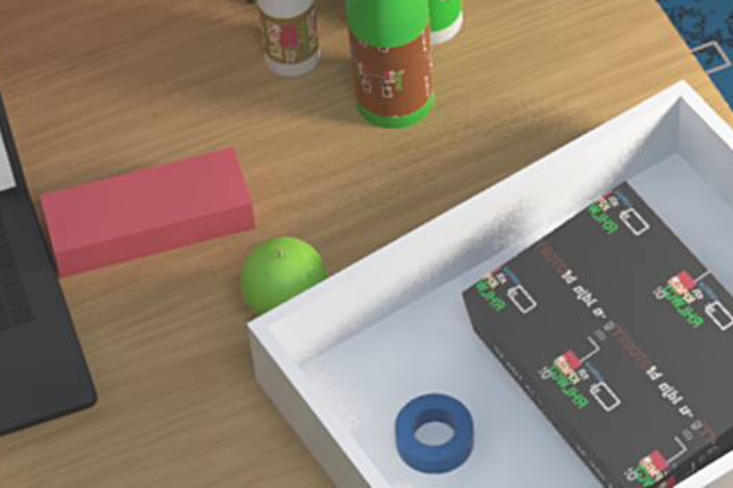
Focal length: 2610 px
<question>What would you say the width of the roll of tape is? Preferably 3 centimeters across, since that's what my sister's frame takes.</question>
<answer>6 centimeters</answer>
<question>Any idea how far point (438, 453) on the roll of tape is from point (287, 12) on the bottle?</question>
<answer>40 centimeters</answer>
